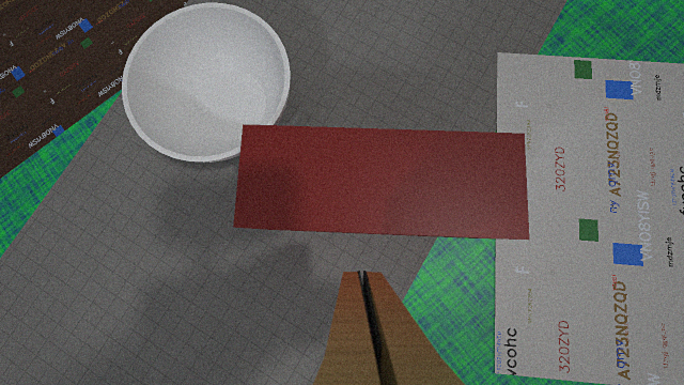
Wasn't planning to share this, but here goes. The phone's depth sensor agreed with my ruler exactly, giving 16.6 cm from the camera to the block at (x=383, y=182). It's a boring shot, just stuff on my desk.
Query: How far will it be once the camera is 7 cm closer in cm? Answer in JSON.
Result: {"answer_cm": 9.6}
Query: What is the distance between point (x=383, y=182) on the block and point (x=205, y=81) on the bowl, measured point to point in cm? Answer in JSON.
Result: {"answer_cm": 19.4}
